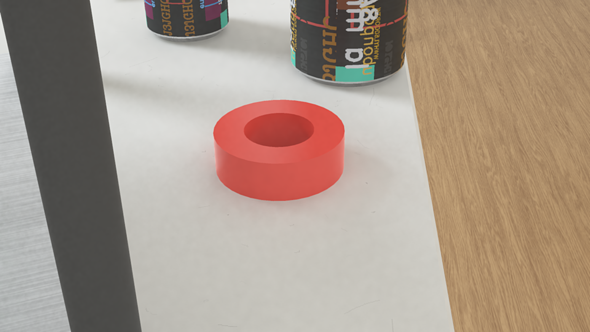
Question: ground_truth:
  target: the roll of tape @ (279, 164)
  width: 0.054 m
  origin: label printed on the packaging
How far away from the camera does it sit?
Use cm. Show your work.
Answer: Real size = 5.4 cm (given)
Endpoints: (214, 150), (344, 150)
Size in pixels = 344 − 214 = 130 px
Focal length ≈ 770 px
Depth = focal length × real size ÷ size in pixels = 770 × 5.4 ÷ 130 = 32.0 cm
